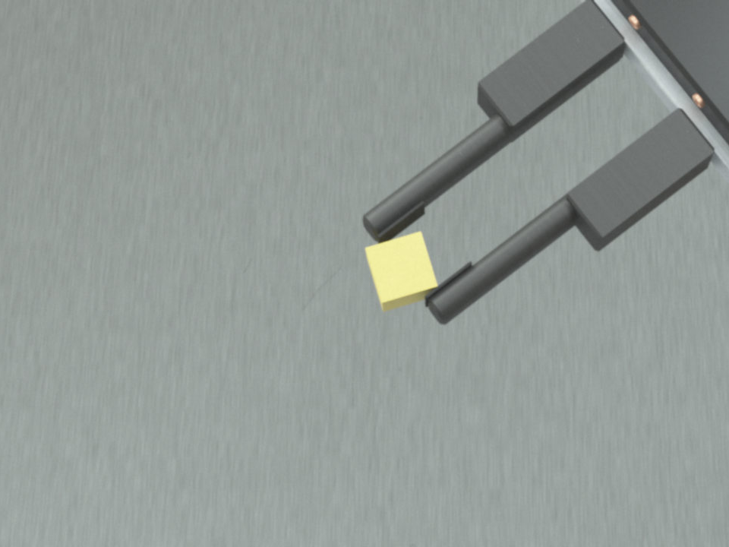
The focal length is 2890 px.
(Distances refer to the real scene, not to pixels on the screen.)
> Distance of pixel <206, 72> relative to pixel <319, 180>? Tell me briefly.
14.1 cm or so.
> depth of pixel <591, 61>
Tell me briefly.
Maybe 96.7 cm.
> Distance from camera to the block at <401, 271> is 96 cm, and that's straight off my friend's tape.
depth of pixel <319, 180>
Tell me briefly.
220.8 cm.
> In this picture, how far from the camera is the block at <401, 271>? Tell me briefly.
96 cm.
